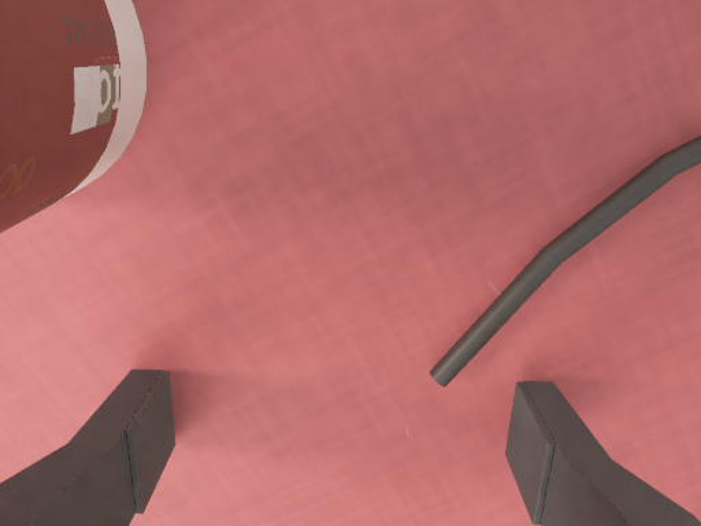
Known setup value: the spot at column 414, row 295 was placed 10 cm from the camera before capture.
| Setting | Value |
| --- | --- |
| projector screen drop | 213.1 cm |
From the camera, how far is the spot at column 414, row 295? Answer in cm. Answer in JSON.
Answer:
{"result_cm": 10}
